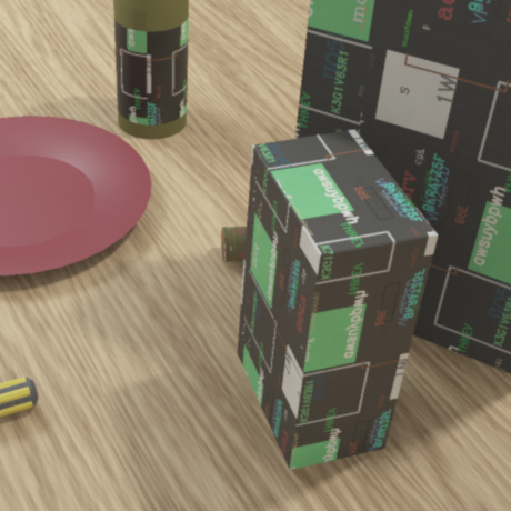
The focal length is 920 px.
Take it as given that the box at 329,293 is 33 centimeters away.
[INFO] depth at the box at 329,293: 33 centimeters
